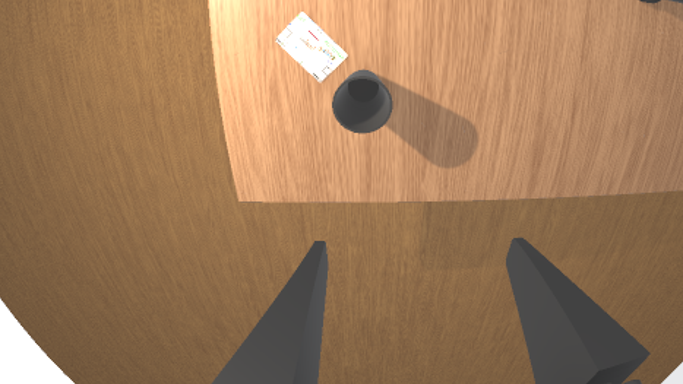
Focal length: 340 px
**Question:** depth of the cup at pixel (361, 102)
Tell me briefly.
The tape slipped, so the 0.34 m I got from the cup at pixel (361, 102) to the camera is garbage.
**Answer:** Roughly 0.451 m.

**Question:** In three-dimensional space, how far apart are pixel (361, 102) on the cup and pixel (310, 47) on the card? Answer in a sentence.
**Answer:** It comes to 0.102 m.

